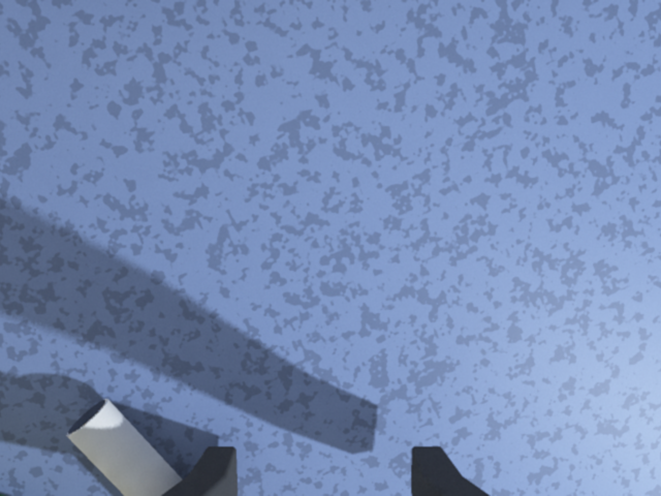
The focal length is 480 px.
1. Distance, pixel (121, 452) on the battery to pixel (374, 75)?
13.3cm.
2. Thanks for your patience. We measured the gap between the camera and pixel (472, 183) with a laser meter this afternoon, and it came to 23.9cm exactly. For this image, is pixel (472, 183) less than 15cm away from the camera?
No.
